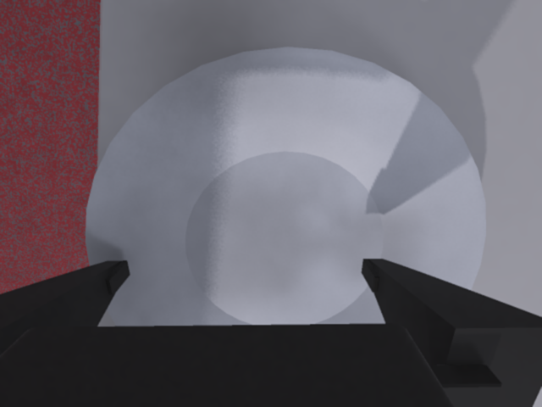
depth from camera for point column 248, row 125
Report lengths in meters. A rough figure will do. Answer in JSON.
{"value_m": 0.11}
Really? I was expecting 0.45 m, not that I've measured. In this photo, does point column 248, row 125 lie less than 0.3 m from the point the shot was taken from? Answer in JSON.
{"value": true}
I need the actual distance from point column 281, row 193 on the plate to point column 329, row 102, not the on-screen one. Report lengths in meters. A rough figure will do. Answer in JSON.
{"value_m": 0.05}
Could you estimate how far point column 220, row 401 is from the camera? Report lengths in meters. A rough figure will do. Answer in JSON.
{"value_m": 0.04}
